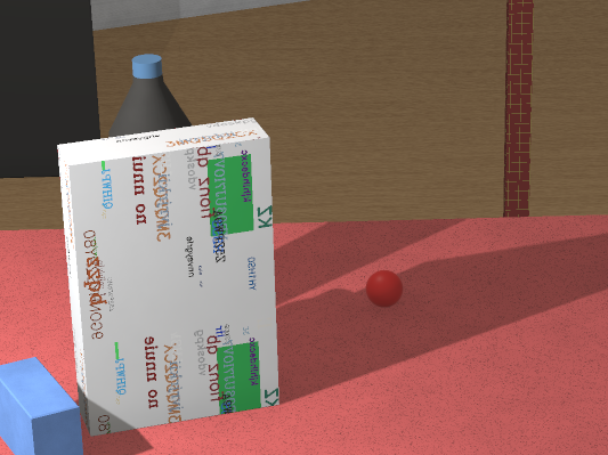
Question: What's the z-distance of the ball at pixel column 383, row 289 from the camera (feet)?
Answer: 7.4 ft

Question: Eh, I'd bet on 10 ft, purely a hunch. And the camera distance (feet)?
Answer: 7.4 ft

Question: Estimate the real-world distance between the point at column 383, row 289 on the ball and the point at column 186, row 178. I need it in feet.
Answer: 1.2 ft

